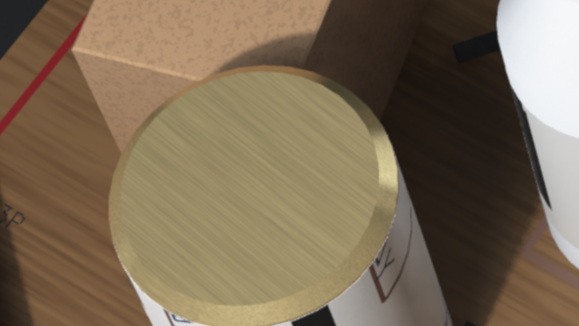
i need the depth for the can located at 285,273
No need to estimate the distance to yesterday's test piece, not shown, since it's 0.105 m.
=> Roughly 0.891 m
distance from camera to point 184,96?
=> Roughly 0.92 m
